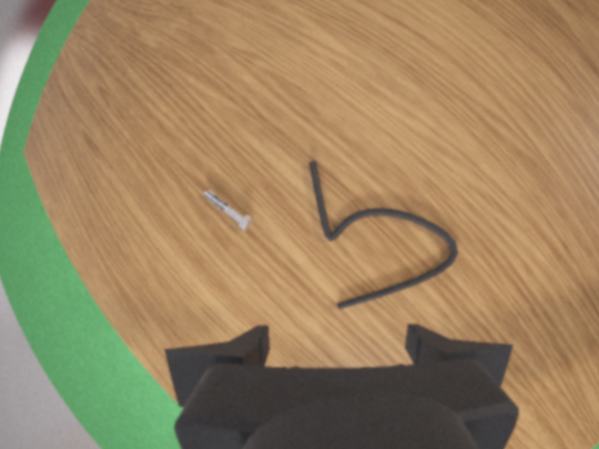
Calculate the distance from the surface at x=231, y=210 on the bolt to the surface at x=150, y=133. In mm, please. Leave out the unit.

152

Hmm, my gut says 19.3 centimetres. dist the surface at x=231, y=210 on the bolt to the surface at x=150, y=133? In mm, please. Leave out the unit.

152

